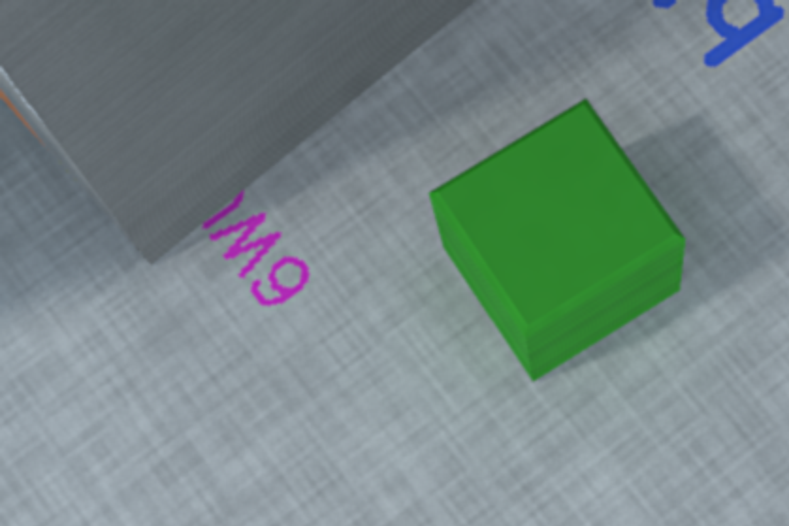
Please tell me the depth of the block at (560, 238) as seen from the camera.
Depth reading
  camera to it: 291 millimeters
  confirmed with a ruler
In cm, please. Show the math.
Depth = 29.1 cm (given)
Answer: 29.1 cm
